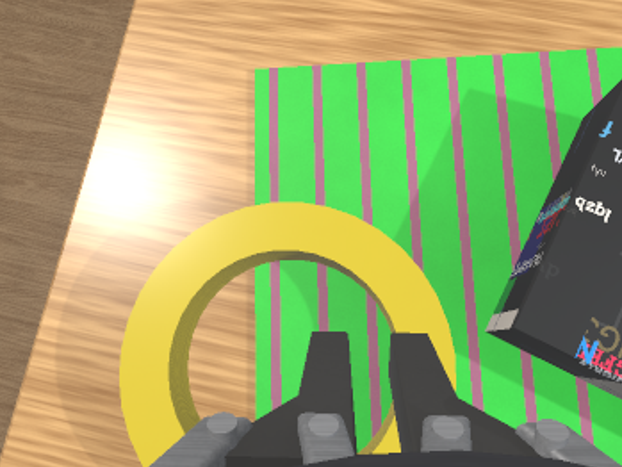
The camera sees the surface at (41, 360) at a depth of 22.9 centimetres.
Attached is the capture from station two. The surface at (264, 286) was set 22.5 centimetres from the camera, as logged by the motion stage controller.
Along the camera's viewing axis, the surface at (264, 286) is 22.5 centimetres out.
